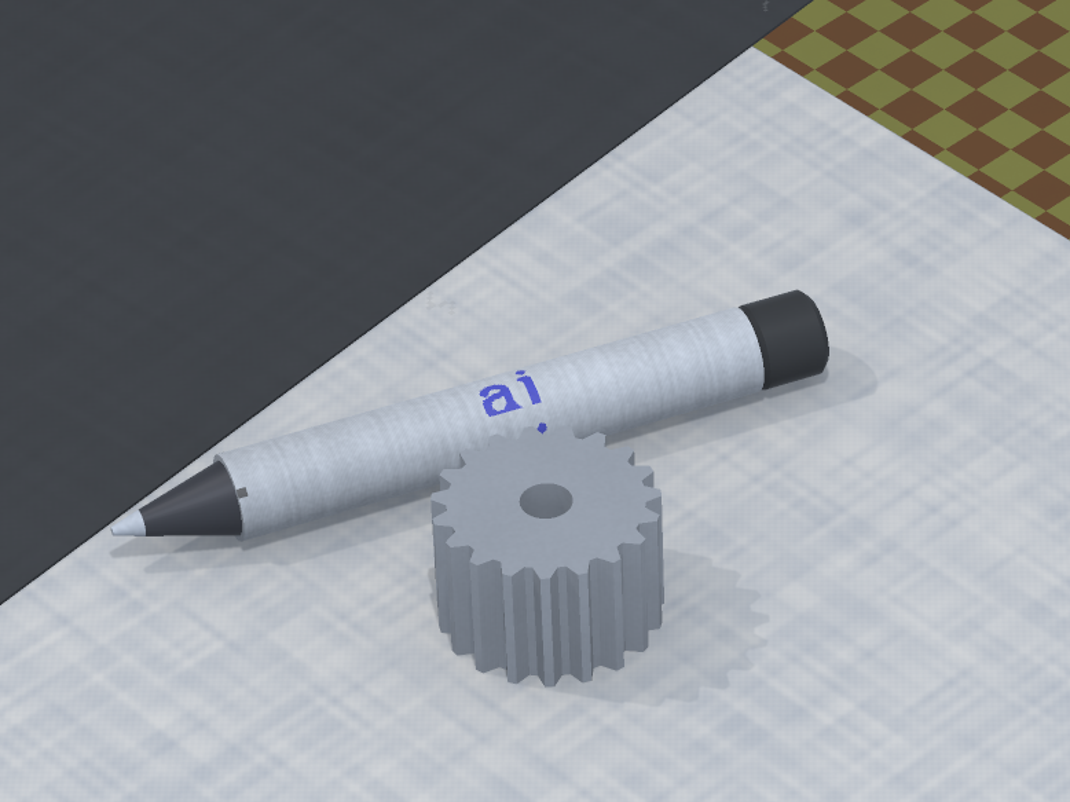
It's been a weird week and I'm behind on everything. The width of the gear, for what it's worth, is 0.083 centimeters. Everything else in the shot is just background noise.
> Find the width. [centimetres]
Roughly 3 centimeters. The 0.083 centimeters figure must have the wrong number or unit.
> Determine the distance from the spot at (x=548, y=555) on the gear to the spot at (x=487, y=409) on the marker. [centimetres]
4.1 centimeters
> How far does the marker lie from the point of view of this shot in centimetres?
77.8 centimeters
